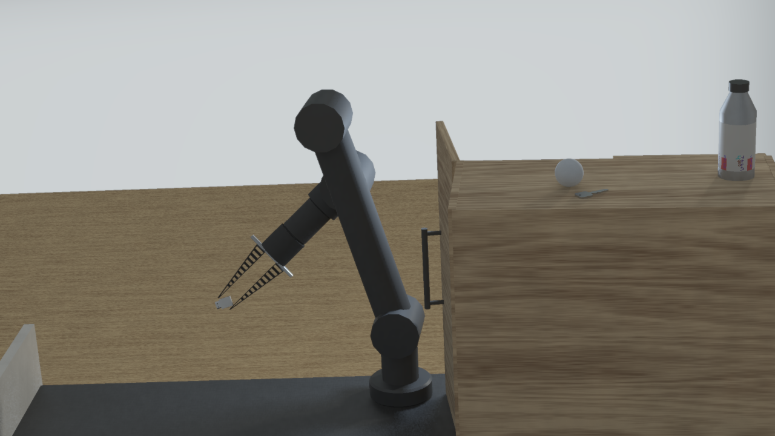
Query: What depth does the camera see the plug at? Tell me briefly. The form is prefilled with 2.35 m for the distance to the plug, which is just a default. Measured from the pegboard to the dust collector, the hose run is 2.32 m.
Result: Around 2.78 m.
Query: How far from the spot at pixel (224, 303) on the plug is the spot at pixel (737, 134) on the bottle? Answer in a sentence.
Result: It comes to 1.04 m.
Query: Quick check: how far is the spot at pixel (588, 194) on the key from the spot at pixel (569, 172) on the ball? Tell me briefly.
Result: Roughly 0.05 m.
